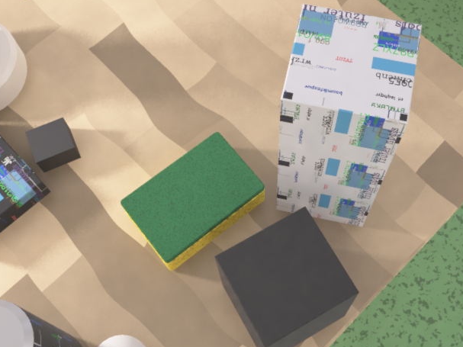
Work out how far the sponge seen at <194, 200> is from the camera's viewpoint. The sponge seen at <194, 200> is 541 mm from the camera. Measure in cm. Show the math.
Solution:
Distance from the camera ≈ 54.1 cm (given)
Answer: 54.1 cm
